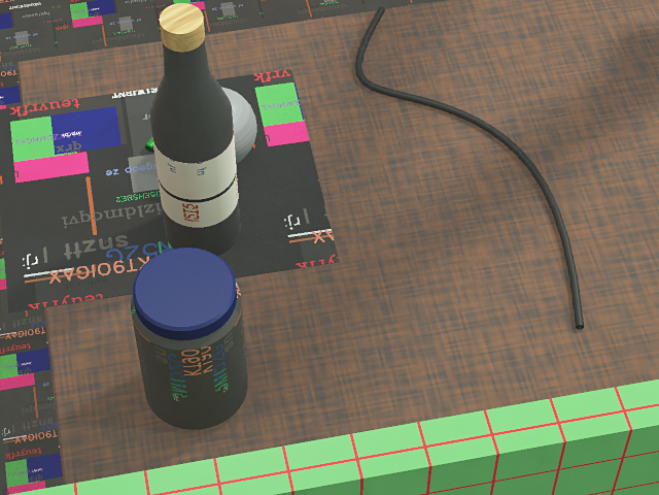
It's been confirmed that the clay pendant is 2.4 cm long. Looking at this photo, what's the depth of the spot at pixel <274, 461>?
58.8 cm
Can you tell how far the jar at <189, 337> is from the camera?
102.4 cm
